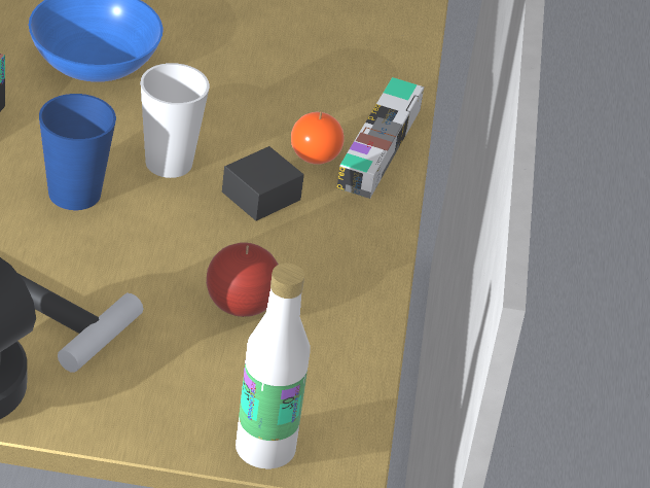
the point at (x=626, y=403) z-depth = 3.45 m
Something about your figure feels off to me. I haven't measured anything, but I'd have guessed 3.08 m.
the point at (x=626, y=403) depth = 3.45 m
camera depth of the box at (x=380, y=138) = 2.35 m
